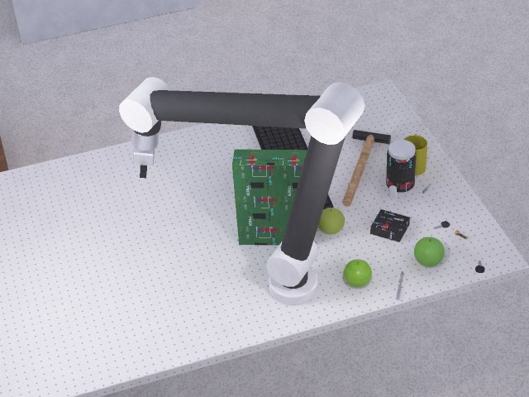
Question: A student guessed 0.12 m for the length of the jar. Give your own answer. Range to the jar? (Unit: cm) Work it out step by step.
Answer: Real span ≈ 14.6 cm
Edge pixels: (400, 192), (402, 140)
Span in the image = sqrt((402 - 400)^2 + (192 - 140)^2) = 52 px
Focal length ≈ 1100 px
Distance = focal length * real span / span in the image = 1100 * 14.6 / 52 = 308.8 cm
